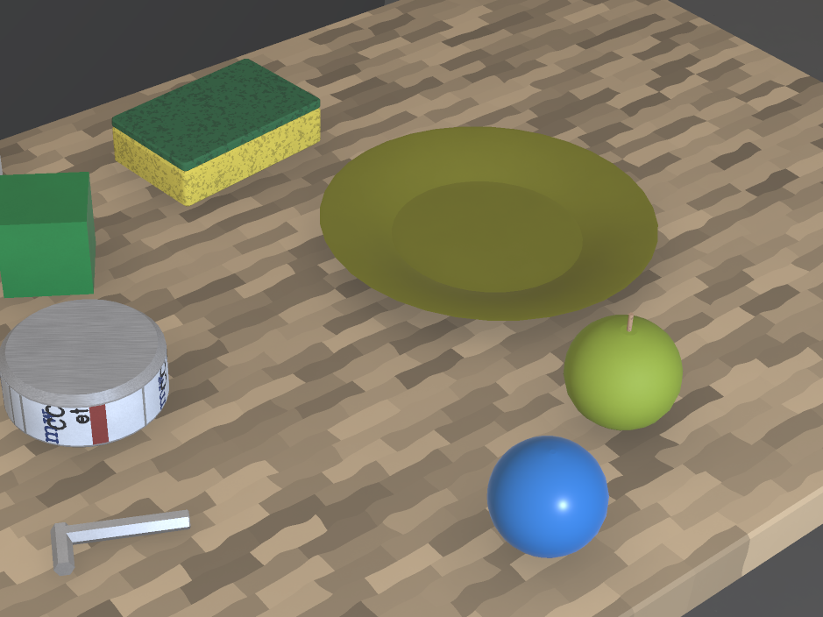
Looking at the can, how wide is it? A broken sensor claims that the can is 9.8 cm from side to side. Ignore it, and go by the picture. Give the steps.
Distance ≈ 85.0 cm
Endpoints: (1, 379), (167, 366)
Apparent size = sqrt((167 - 1)^2 + (379 - 366)^2) = 167 px
Focal length ≈ 1690 px
True size = distance * apparent size / focal length = 85.0 * 167 / 1690 = 8.4 cm
